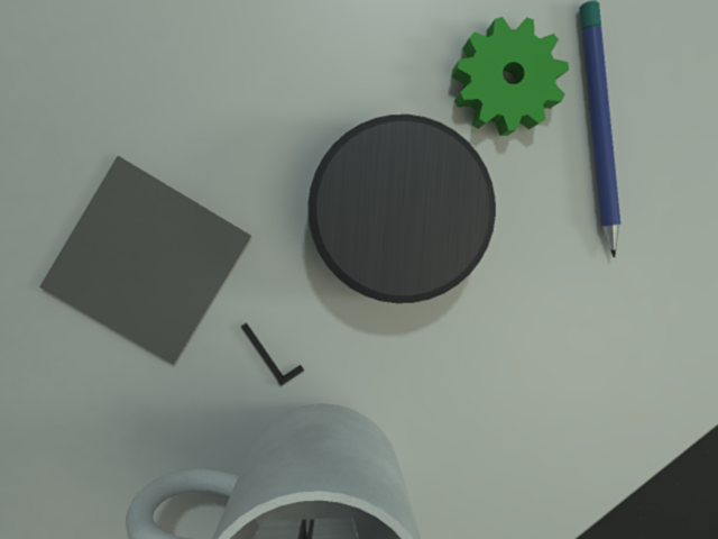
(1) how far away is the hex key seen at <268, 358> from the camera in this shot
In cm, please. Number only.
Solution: 28.6
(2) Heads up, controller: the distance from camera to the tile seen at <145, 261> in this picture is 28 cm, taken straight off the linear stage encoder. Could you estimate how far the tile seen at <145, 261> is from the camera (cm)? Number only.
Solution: 28
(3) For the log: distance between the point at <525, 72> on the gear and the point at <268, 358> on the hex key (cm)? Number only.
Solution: 18.6
